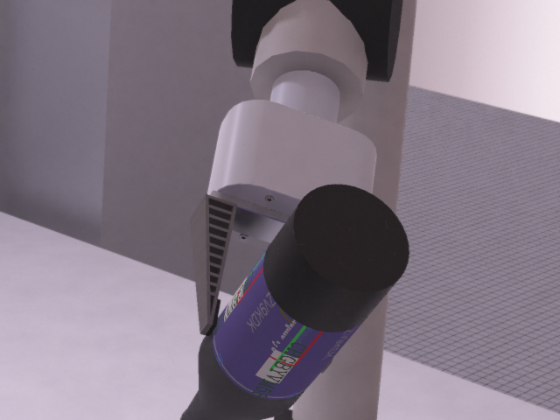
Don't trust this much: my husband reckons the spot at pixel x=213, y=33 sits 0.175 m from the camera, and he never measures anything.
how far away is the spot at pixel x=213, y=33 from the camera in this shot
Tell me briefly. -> About 2.372 m.
